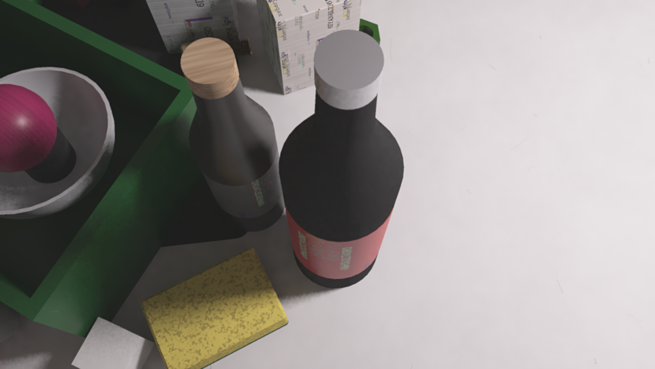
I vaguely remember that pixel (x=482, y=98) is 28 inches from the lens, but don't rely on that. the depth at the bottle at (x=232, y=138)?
About 15.1 inches
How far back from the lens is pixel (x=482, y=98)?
About 23.2 inches
